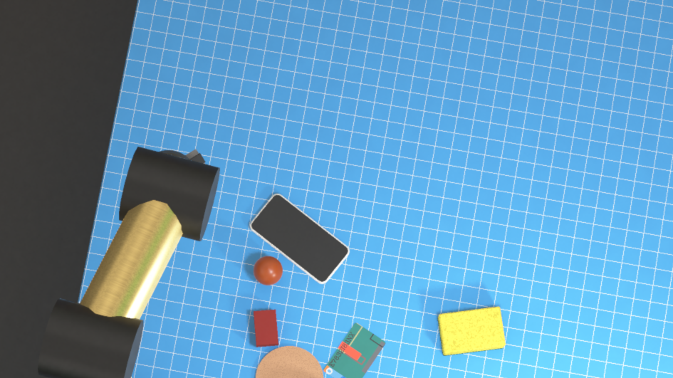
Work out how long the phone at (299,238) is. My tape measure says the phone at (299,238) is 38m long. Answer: I think there's been a mix-up: it looks like 0.14m, not 38m.
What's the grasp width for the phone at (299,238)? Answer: ~0.07m
